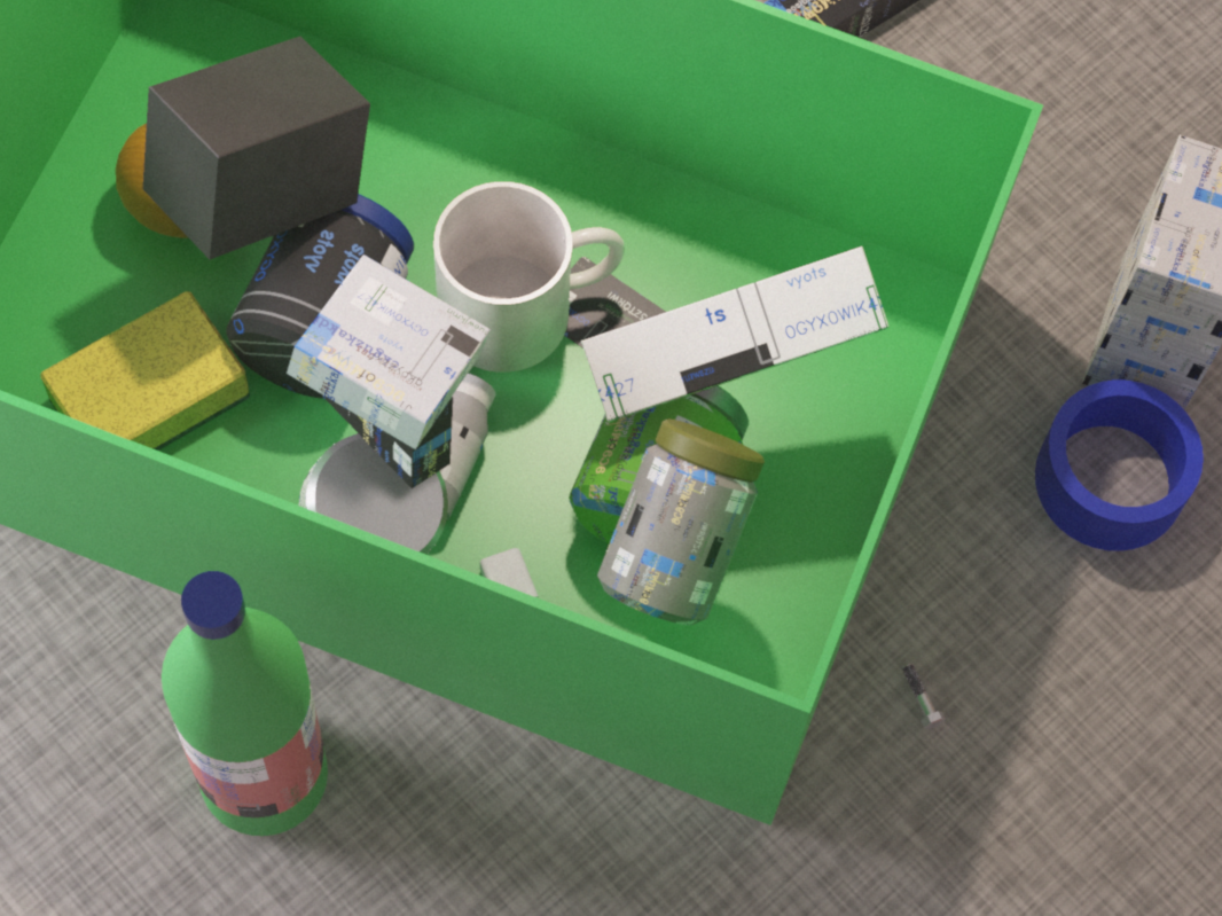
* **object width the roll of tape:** 0.1 m
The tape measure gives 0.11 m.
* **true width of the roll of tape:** 0.11 m
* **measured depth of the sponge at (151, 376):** 1.86 m
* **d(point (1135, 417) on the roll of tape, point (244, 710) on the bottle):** 0.72 m
